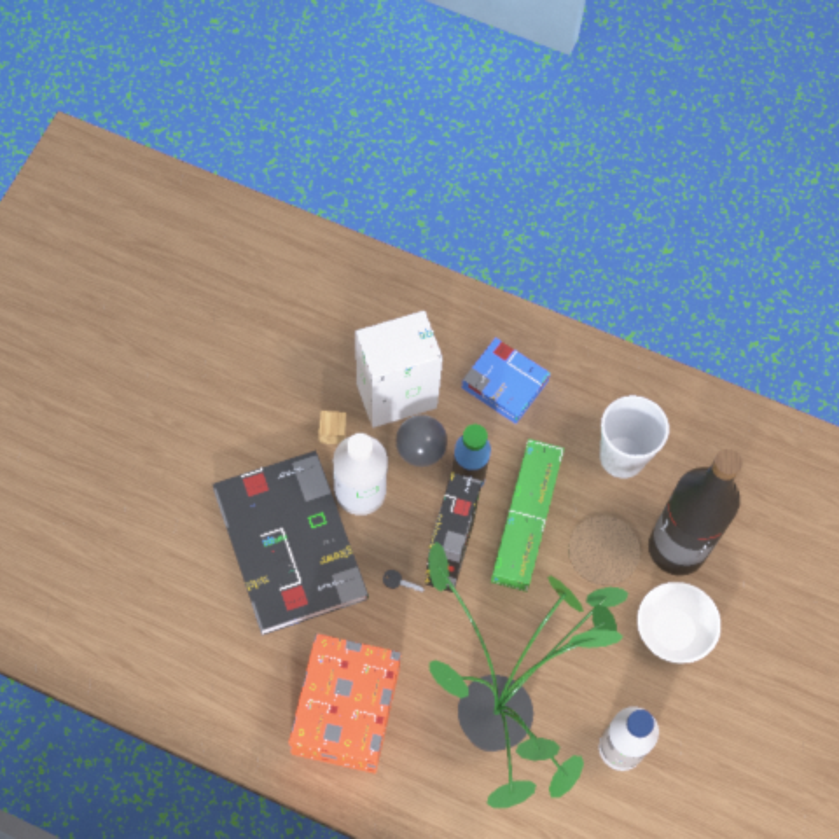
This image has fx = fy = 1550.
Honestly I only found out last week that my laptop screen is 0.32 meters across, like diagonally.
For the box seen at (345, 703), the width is 0.1 meters.
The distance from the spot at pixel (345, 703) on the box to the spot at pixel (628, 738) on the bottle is 0.33 meters.
